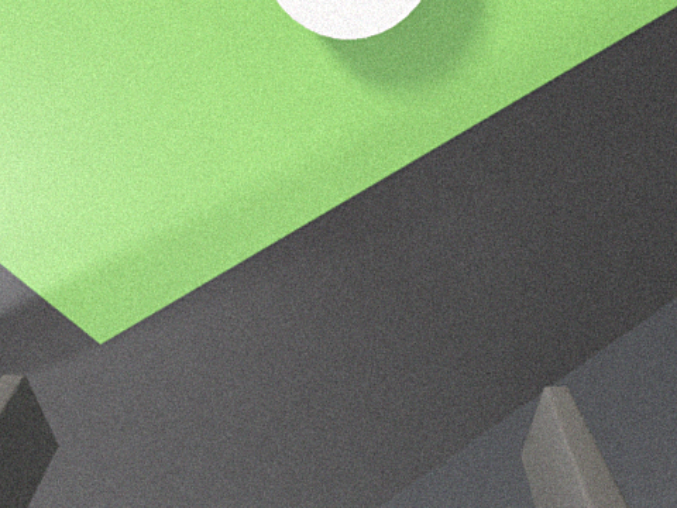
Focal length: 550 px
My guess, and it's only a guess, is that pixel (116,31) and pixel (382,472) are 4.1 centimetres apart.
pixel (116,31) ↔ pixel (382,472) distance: 35 centimetres
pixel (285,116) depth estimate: 26.8 centimetres
